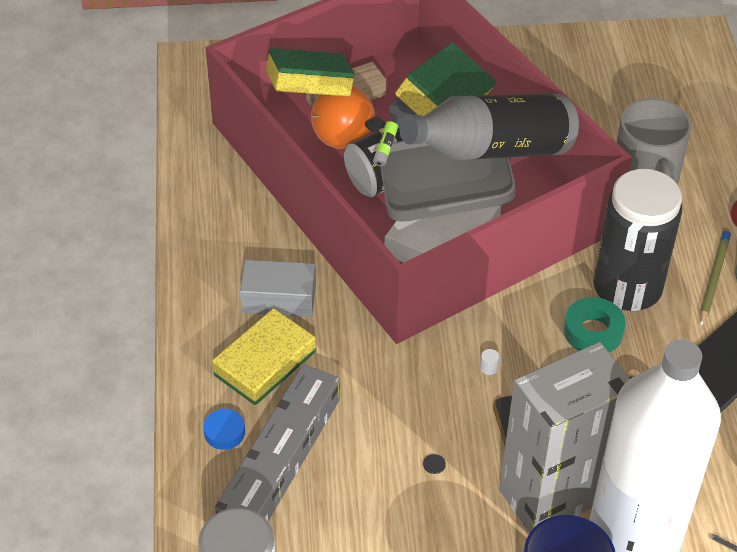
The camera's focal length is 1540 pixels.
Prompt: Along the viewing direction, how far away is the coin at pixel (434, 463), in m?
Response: About 1.54m

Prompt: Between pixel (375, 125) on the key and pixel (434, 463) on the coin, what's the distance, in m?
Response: About 0.42m

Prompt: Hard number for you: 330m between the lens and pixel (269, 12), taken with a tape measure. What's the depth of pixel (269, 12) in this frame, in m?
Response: Roughly 3.11m. The 330m figure must have the wrong number or unit.

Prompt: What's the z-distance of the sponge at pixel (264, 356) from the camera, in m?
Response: About 1.59m

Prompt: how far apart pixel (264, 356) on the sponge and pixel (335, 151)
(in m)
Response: About 0.33m

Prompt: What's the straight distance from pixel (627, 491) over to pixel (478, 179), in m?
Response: About 0.46m

